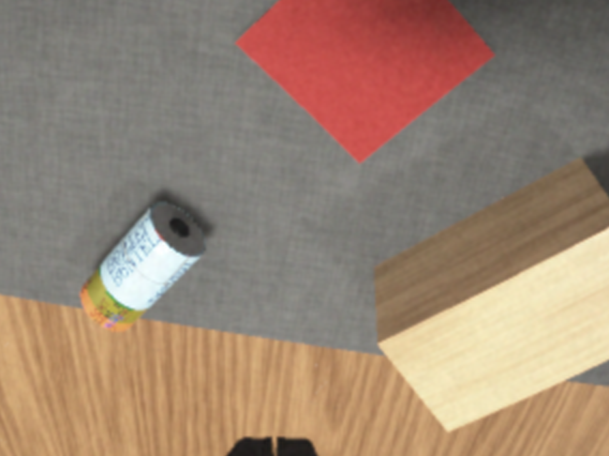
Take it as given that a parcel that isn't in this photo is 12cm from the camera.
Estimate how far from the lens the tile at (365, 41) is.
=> Roughly 21.3cm
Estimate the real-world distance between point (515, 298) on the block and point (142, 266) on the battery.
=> Roughly 13cm
